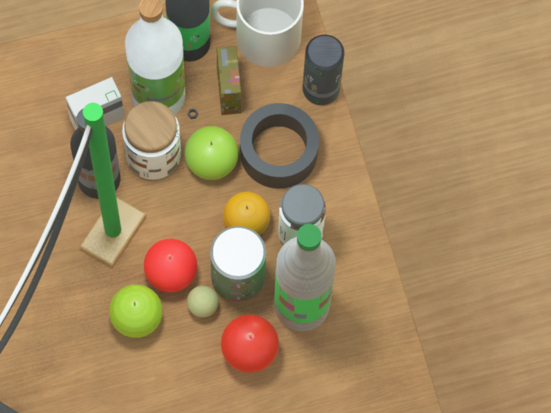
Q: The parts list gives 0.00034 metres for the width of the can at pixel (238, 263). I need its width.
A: That 0.00034 metres doesn't fit this picture. I'd estimate 0.07 metres.
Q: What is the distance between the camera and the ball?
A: Approximately 2.85 metres.
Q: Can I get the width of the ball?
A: Approximately 0.04 metres.
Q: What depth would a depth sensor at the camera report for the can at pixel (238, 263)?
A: Approximately 2.8 metres.
